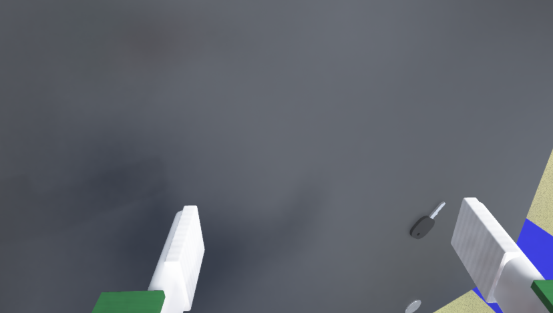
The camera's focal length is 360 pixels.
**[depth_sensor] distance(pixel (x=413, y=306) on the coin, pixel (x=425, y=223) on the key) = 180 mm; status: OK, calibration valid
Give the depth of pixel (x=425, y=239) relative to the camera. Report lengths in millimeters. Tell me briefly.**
433 mm.

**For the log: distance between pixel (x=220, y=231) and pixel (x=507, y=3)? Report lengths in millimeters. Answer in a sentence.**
It comes to 293 mm.

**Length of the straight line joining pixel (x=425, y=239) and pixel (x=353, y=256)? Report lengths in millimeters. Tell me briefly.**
108 mm

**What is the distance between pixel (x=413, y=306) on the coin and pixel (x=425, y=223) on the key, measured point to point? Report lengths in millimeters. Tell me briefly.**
According to the information above, 180 mm.

